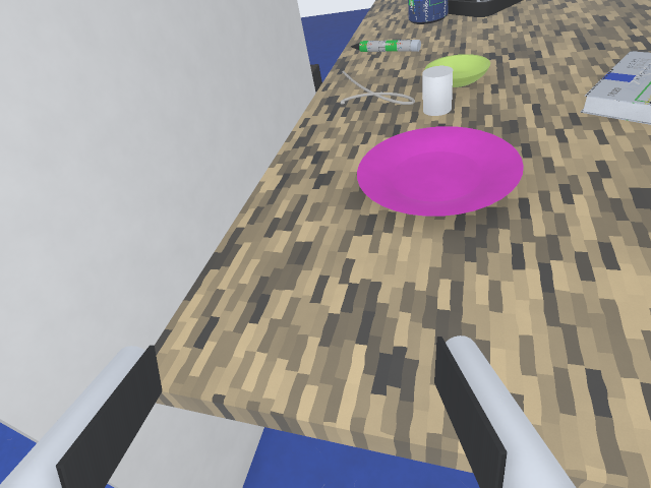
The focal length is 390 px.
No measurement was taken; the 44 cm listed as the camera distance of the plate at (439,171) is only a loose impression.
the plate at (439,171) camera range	39.3 cm
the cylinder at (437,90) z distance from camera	46.3 cm
